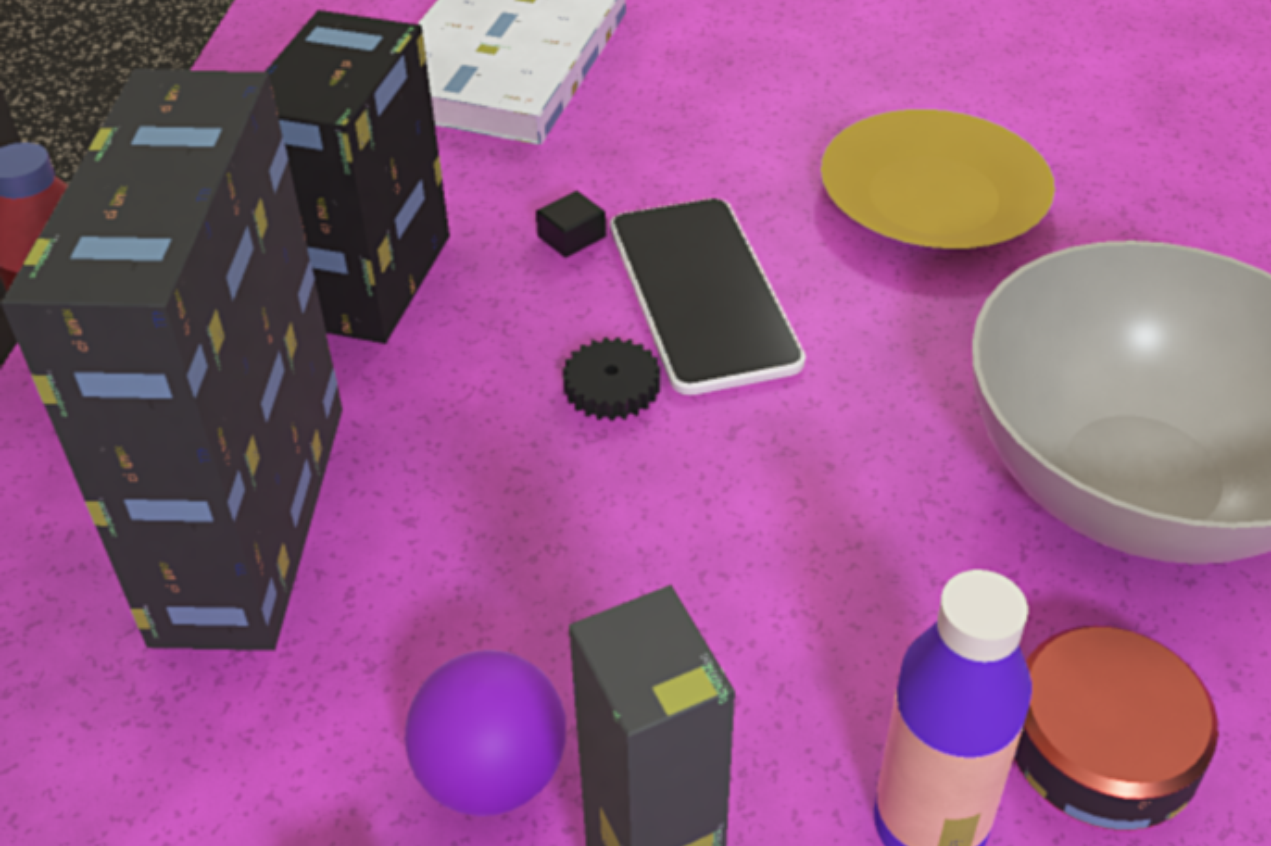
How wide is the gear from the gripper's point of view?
It measures about 0.052 metres.
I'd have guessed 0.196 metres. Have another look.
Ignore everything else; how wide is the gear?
Looks like 0.052 metres.
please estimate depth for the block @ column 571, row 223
Somewhere near 0.864 metres.
